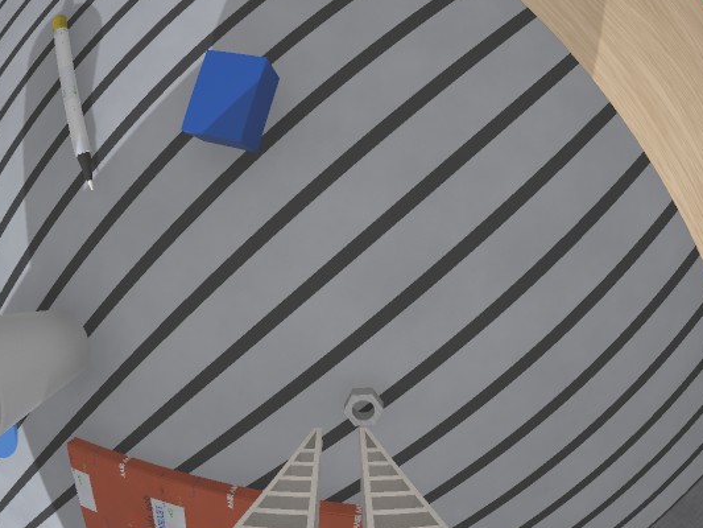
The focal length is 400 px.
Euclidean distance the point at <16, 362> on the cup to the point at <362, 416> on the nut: 19.4cm.
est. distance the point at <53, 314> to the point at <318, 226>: 18.3cm.
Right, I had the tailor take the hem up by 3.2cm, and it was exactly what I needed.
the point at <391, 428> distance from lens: 22cm.
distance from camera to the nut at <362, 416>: 21.5cm.
